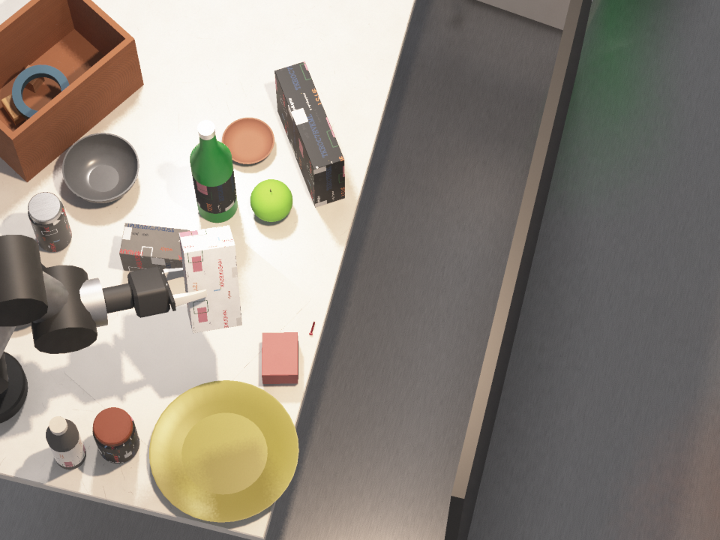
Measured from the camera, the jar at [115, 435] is 325 cm away.
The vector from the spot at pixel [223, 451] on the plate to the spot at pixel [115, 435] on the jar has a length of 20 cm.
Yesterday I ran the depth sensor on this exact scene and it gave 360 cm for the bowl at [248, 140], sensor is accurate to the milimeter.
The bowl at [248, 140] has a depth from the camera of 360 cm.
